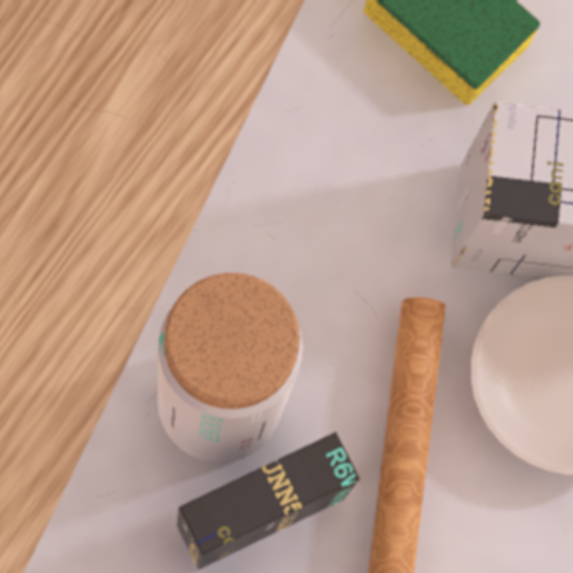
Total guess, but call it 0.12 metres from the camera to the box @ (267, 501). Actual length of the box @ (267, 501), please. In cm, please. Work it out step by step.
Depth ~ 79.6 cm
Edge pixels: (185, 540), (350, 460)
Span in the image = sqrt((350 - 185)**2 + (540 - 460)**2) = 183 px
Focal length ~ 1550 px
Physical span = depth * span in the image / focal length = 79.6 * 183 / 1550 = 9.4 cm
